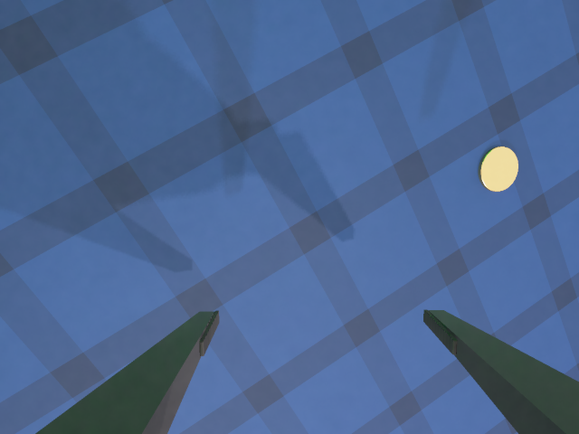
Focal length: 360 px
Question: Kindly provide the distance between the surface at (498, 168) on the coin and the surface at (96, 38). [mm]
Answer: 167

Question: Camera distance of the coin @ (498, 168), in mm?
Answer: 162

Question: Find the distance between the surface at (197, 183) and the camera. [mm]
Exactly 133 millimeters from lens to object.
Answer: 133

